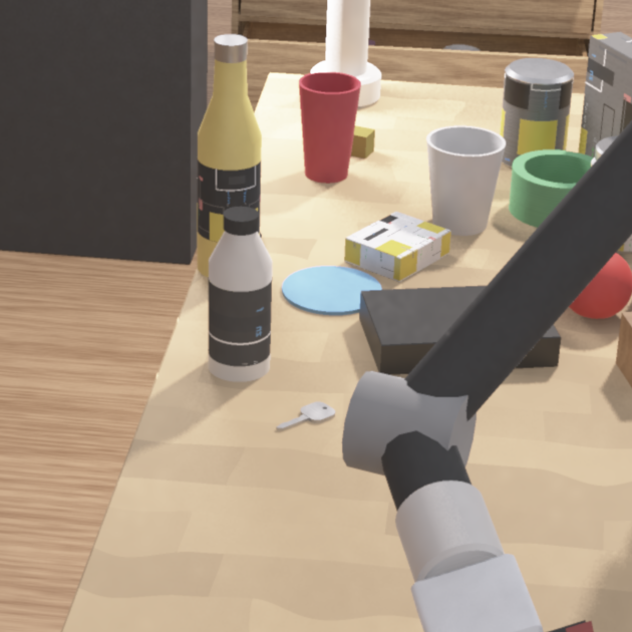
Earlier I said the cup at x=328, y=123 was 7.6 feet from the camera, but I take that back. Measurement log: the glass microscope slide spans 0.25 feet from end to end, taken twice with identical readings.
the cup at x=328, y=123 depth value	6.1 feet.
